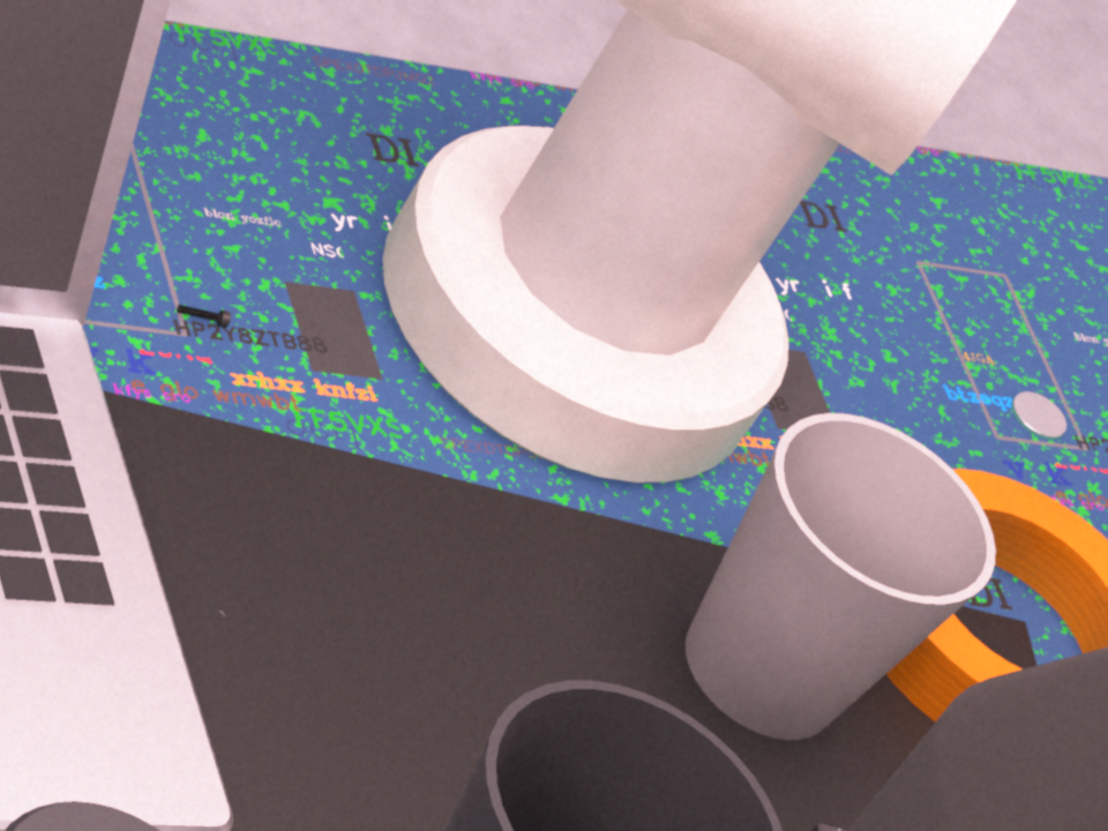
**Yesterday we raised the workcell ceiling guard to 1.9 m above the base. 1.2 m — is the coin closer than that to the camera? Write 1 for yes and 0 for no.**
0

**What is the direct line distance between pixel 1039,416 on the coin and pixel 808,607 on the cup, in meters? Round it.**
0.3

